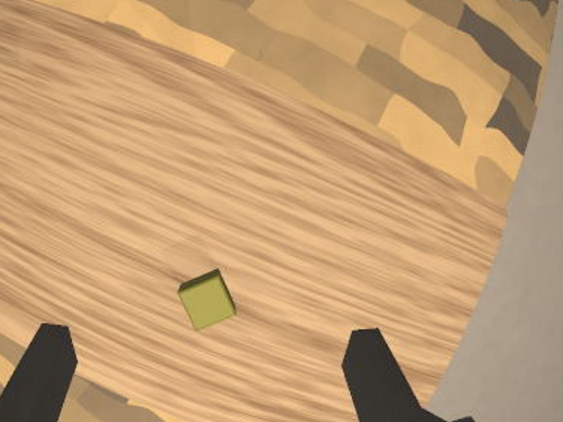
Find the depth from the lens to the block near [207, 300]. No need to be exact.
approx. 0.23m
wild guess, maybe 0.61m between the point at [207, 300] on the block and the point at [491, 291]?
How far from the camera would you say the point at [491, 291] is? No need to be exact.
approx. 1.26m
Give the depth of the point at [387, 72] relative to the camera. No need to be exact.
approx. 0.27m
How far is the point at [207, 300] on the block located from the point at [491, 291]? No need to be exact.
approx. 1.31m
